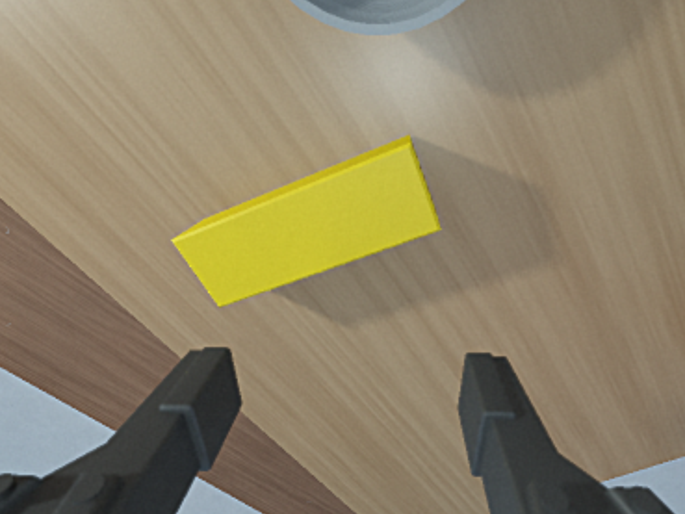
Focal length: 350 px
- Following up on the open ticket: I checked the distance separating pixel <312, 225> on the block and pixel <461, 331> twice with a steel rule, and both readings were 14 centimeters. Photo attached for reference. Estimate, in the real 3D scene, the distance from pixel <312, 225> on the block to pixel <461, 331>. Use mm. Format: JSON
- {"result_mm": 140}
